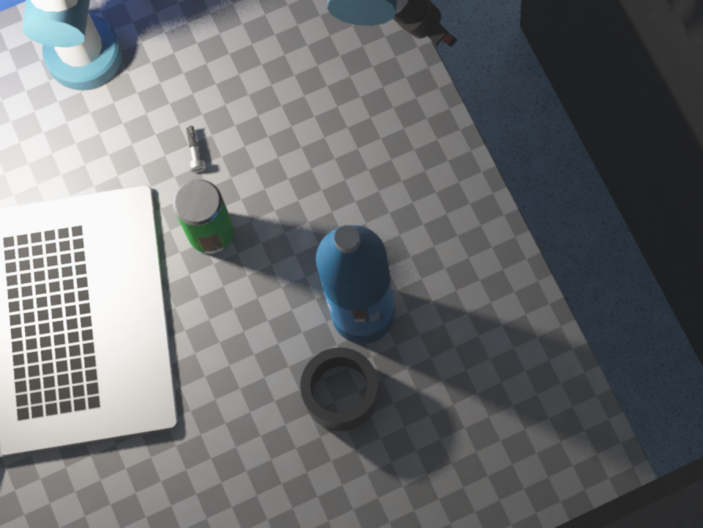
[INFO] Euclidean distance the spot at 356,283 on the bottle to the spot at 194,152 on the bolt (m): 0.43
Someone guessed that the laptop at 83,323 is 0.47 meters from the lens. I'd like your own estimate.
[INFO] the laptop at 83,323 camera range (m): 2.23
